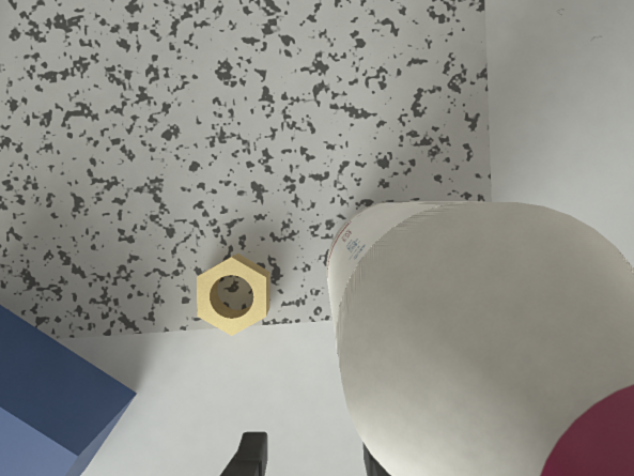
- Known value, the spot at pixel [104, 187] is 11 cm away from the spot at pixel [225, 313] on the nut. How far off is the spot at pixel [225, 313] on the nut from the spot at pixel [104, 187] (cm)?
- 11 cm
